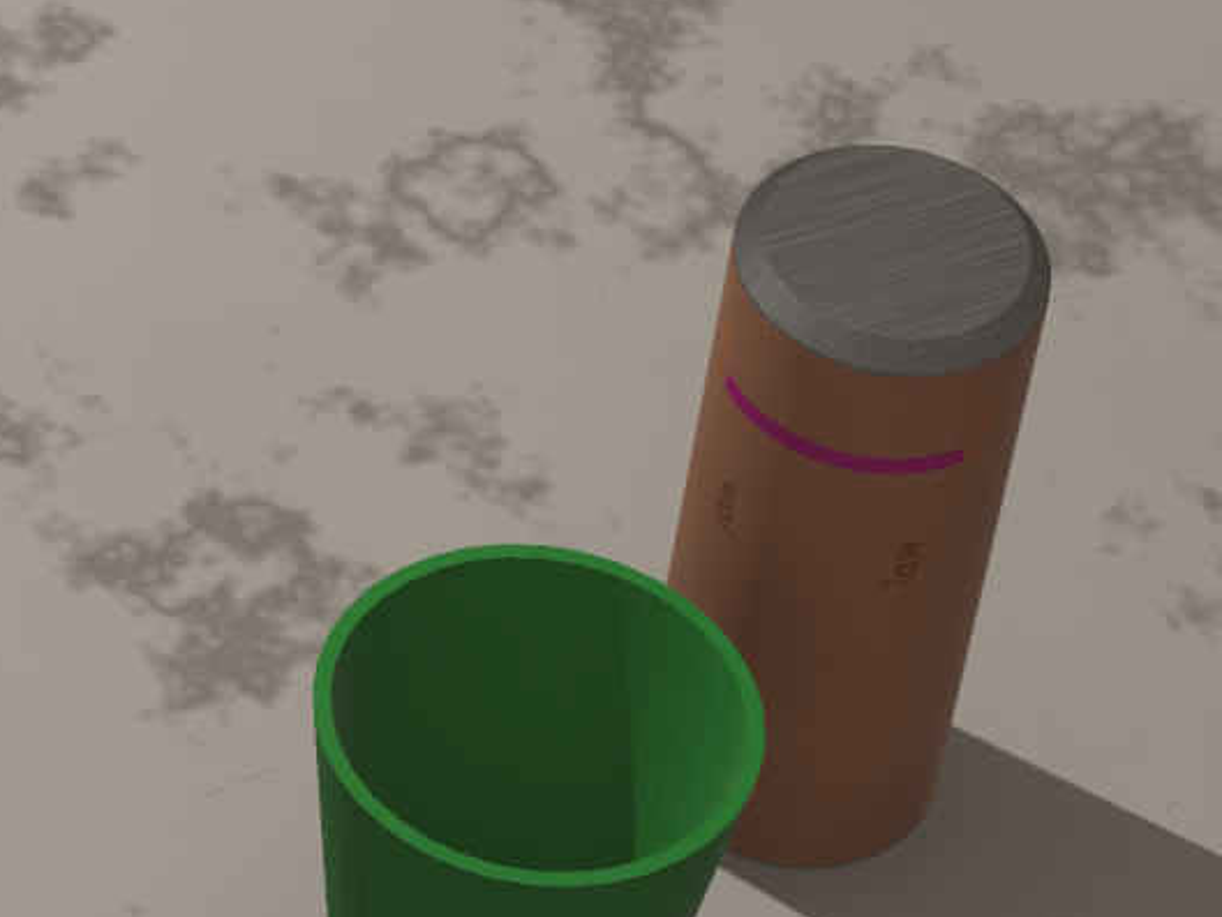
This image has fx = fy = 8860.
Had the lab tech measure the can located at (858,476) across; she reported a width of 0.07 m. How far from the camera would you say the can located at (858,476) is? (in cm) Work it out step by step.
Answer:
True span: about 7.0 cm (as stated)
Edge pixels: (687, 476), (995, 537)
Span in the image = sqrt((995 - 687)^2 + (537 - 476)^2) = 314 px
Depth = focal length * true span / span in the image = 8860 * 7.0 / 314 = 197.5 cm
